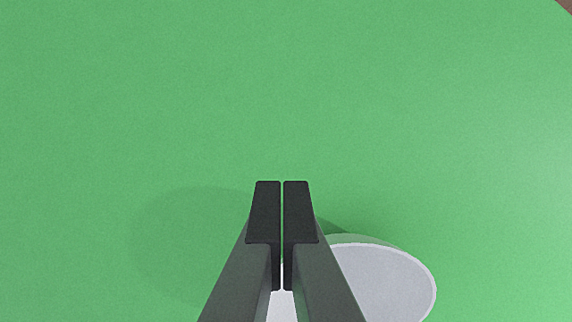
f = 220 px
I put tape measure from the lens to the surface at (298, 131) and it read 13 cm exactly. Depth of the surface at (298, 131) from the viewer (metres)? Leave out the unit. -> 0.13
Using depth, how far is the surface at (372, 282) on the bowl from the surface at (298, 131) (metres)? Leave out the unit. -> 0.144
